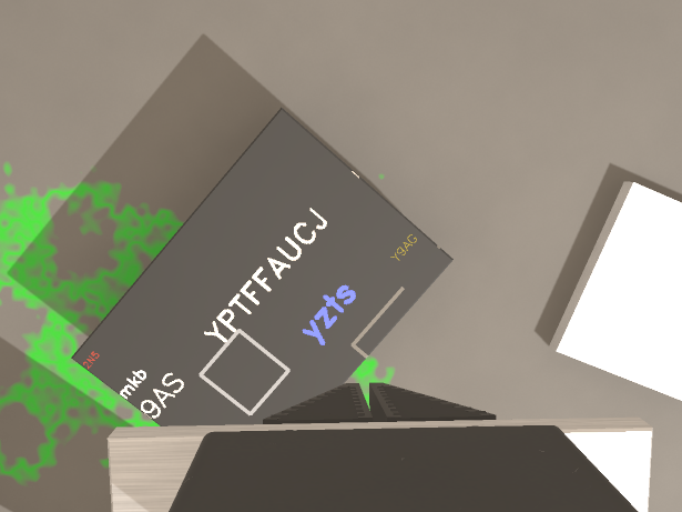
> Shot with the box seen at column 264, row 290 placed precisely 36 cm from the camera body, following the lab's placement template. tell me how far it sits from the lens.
36 cm
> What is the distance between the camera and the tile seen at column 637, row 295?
41 cm
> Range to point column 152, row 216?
39.4 cm
